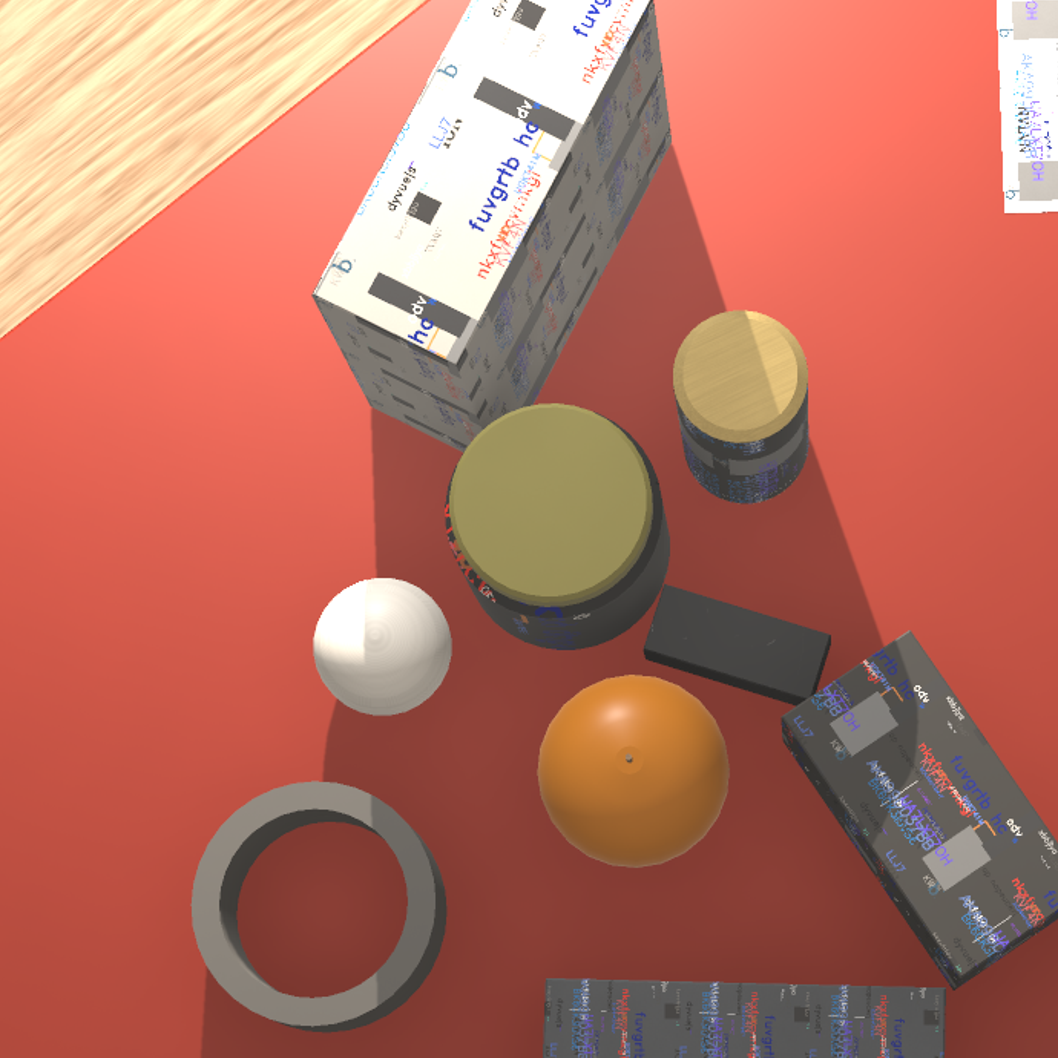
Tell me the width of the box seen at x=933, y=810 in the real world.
Around 0.07 metres, I'd say.
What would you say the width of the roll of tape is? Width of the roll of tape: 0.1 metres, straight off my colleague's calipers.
0.1 metres
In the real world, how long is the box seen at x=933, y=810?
0.12 metres.
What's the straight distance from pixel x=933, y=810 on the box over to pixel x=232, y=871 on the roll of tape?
It comes to 0.28 metres.
